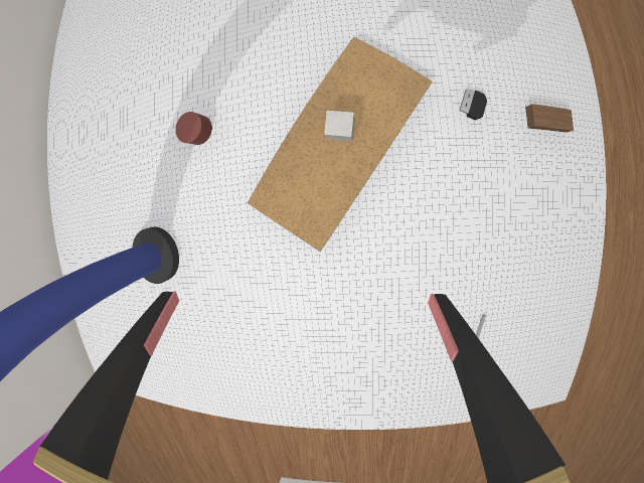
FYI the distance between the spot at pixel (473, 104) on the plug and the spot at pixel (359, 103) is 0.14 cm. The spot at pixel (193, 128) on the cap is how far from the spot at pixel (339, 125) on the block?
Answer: about 0.197 metres
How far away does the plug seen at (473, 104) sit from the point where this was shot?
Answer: about 0.304 metres
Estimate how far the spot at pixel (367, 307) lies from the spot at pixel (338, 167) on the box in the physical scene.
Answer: about 0.188 metres
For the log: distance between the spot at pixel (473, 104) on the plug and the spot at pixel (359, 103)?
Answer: I think there's been a mix-up: it looks like 0.144 metres, not 0.14 cm.
